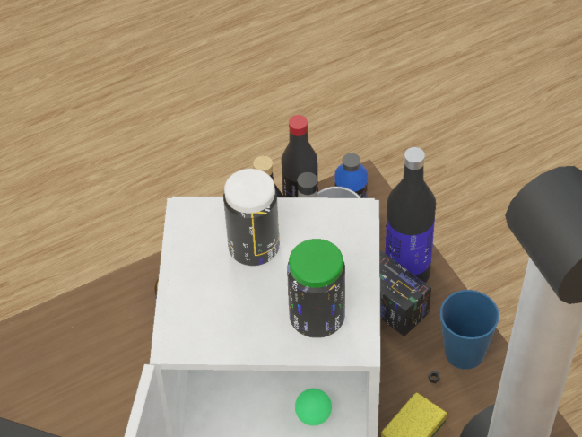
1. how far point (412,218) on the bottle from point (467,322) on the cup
0.2 m
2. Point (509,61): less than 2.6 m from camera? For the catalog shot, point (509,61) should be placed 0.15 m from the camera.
no
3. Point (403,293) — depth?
2.32 m
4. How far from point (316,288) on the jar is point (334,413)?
0.44 m
